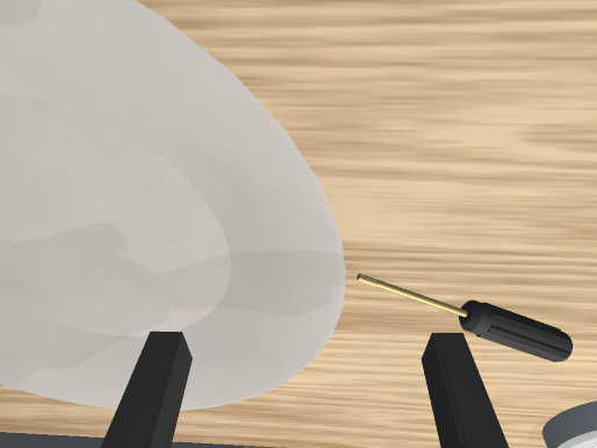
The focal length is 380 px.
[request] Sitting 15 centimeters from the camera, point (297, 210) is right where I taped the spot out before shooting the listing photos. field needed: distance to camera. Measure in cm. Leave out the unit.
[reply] 15
